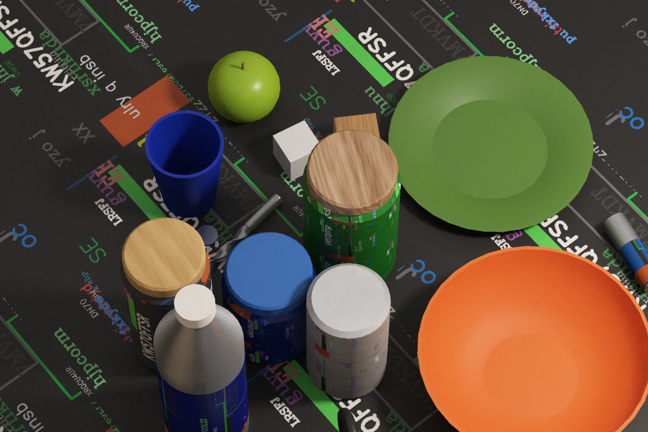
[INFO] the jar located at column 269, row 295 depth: 1.8 metres
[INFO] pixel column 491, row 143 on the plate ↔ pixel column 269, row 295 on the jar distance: 0.3 metres
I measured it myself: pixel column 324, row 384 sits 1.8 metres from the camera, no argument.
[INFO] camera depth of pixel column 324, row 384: 1.8 metres
